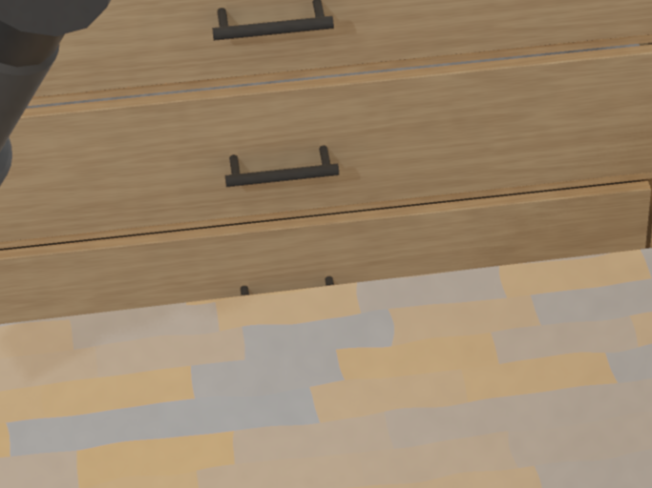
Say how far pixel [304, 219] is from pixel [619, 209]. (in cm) ~30cm
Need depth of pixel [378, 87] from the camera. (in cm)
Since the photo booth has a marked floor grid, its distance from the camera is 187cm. 187cm
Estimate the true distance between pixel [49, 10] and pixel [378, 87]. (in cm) ~96cm
